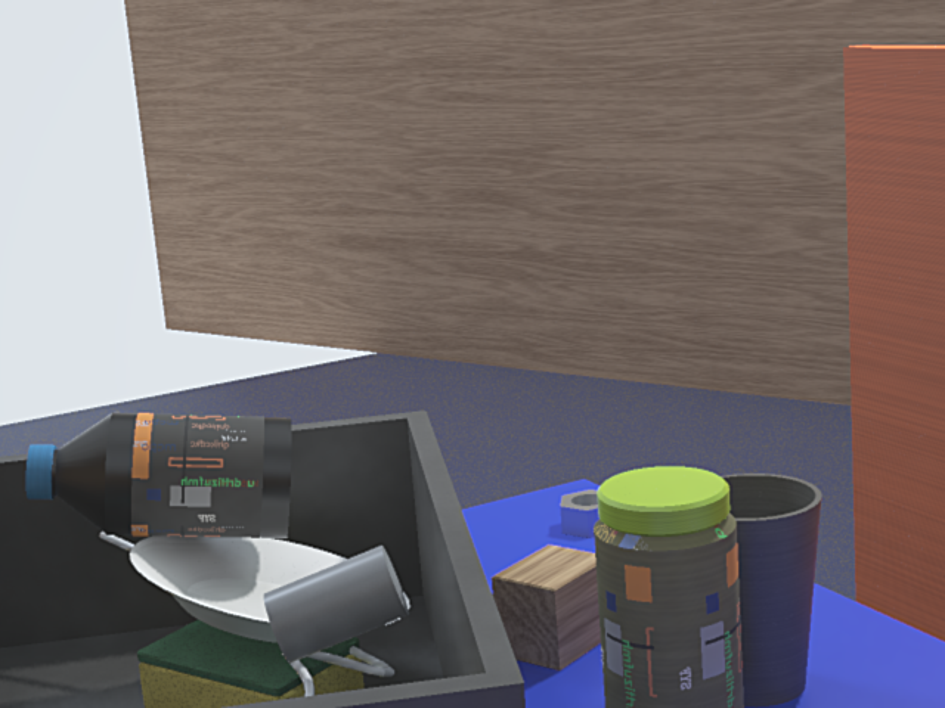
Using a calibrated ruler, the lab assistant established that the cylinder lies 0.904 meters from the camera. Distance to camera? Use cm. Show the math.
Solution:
Distance ~ 90.4 cm (as stated)
Answer: 90.4 cm
